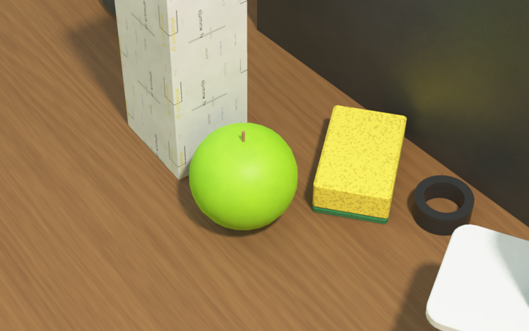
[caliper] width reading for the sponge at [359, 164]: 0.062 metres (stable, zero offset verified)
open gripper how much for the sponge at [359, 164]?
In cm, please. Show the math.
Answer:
True size = 6.2 cm (from the question)
There's nothing to calculate: the width is 6.2 cm.
